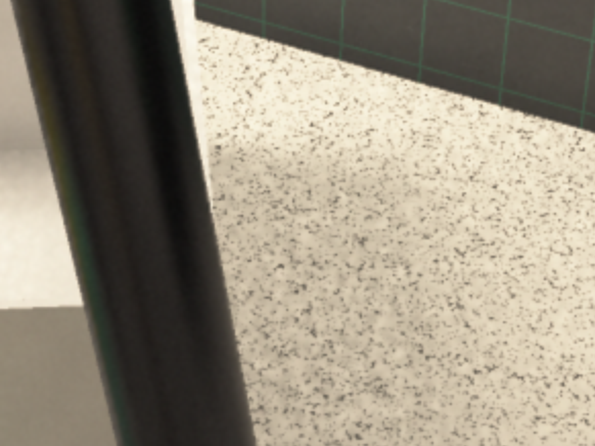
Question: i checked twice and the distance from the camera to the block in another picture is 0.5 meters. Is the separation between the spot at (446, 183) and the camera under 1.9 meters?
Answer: yes

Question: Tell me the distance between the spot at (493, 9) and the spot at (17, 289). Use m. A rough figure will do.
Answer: 0.4 meters

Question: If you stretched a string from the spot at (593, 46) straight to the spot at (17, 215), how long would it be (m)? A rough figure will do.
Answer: 0.4 meters

